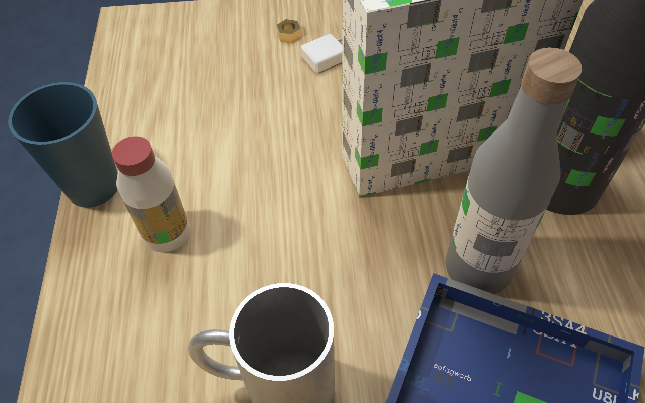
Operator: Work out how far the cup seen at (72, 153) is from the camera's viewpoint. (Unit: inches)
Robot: around 20.1 in
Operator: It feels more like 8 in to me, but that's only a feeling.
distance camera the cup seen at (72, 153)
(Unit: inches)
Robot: around 20.1 in
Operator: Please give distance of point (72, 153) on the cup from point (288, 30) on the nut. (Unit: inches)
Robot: around 12.7 in
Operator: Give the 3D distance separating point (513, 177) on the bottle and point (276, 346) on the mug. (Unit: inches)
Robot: around 8.7 in
